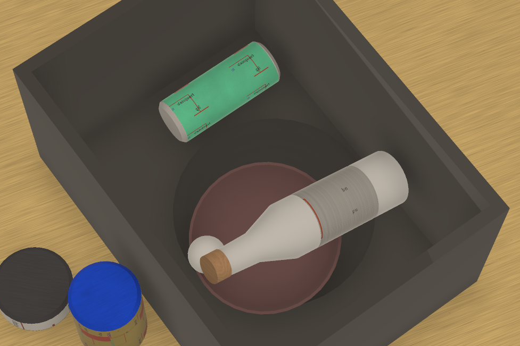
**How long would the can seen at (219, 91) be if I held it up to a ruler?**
approximately 0.14 m

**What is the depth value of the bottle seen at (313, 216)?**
approximately 1.53 m

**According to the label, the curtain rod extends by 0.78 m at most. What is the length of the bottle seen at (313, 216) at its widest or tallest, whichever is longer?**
approximately 0.24 m

